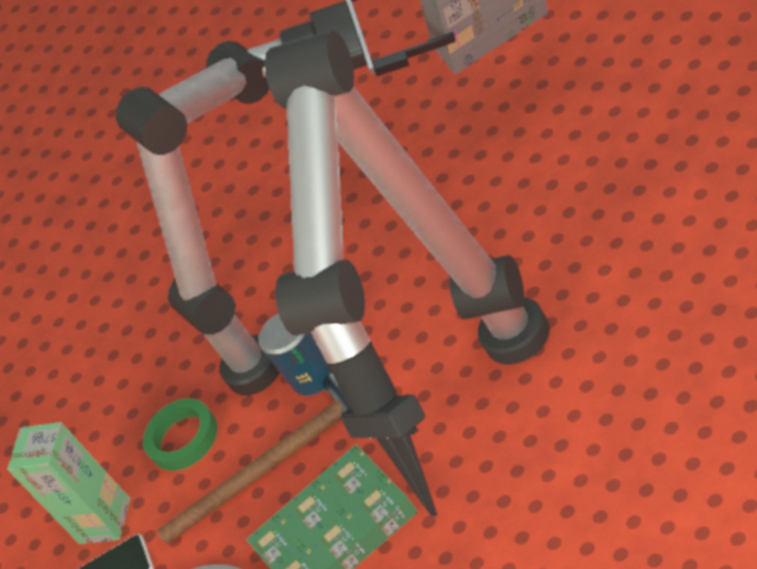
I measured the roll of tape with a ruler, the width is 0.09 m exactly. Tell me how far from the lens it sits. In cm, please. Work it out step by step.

Physical size ≈ 9.0 cm (given)
Endpoints: (153, 461), (207, 406)
Size in pixels = √((207 − 153)² + (461 − 406)²) = 77 px
Focal length ≈ 2190 px
Depth = focal length × physical size / size in pixels = 2190 × 9.0 / 77 = 256.0 cm
